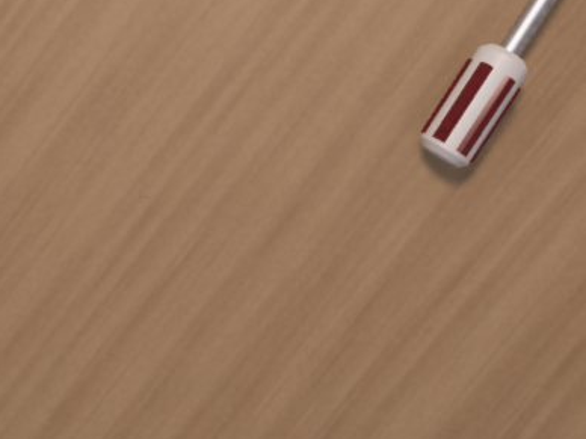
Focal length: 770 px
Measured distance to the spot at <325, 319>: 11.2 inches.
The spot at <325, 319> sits 11.2 inches from the camera.
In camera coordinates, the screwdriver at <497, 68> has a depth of 10.1 inches.
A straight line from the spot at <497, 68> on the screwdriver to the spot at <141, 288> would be 5.8 inches long.
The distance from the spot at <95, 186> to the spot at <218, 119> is 2 inches.
